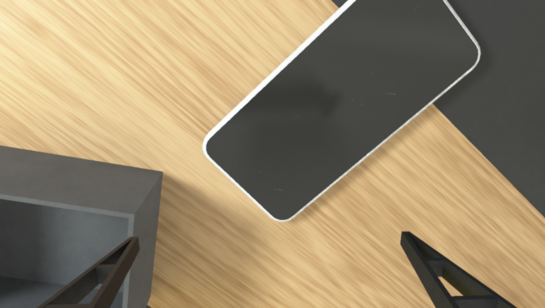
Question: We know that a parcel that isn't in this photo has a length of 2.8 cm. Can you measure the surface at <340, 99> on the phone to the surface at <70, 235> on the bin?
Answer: about 18.6 cm

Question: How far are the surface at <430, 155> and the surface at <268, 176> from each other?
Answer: about 9.9 cm

